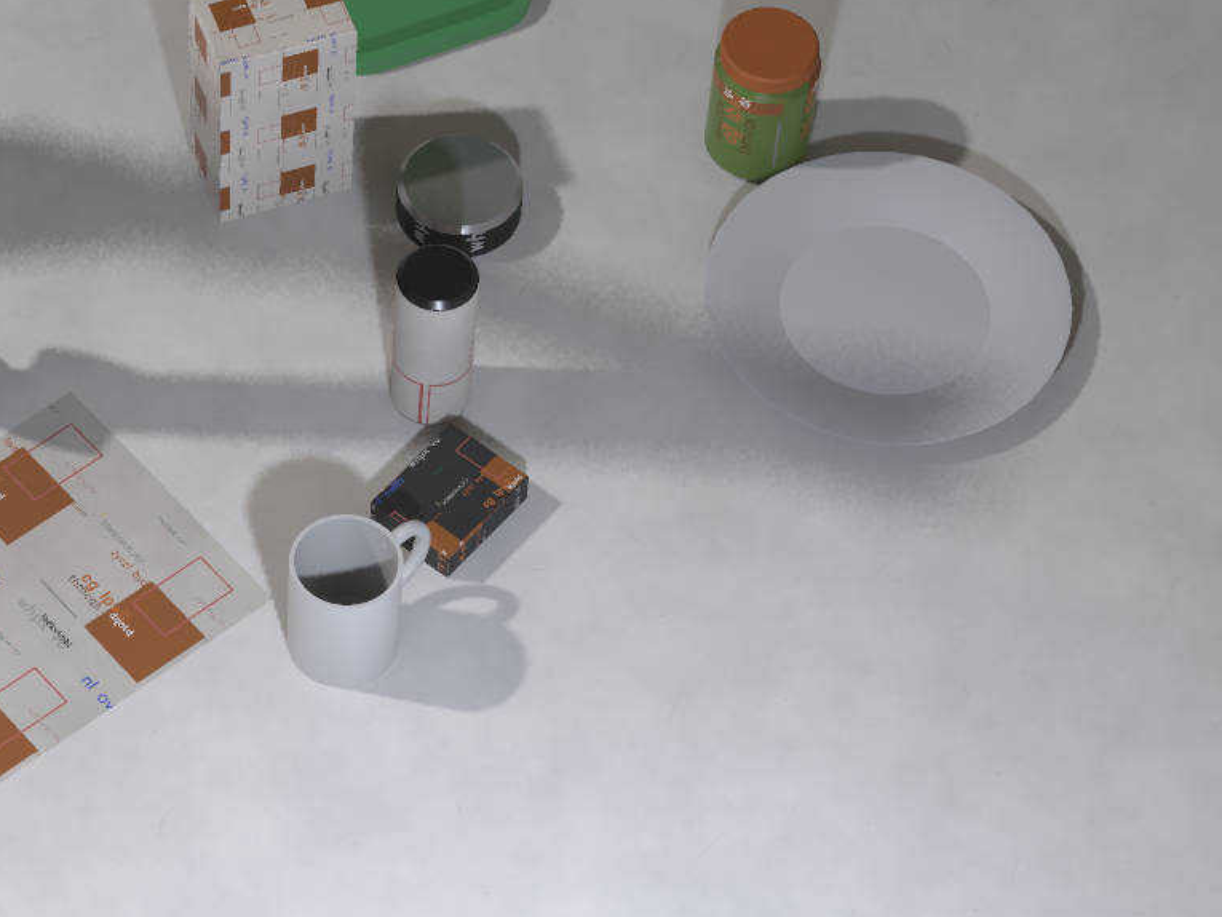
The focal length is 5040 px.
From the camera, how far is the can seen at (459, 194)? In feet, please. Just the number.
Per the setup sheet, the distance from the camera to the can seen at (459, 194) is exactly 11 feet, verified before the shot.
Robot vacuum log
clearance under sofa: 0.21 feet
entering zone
11
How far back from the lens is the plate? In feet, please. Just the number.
11
